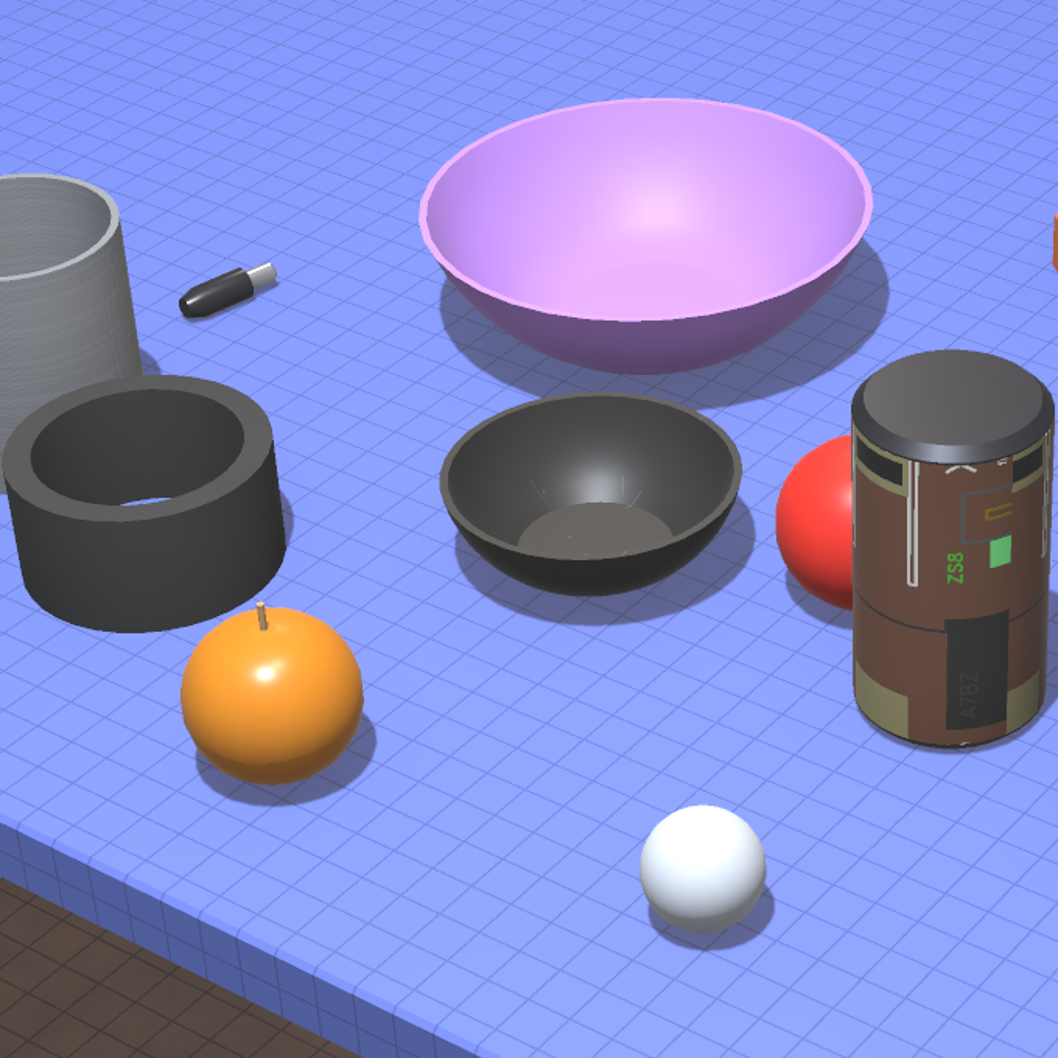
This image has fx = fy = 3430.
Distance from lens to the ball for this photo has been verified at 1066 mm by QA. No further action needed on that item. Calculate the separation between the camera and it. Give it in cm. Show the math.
Distance from the camera ≈ 106.6 cm (your figure)
No estimate is needed, so the answer is 106.6 cm.
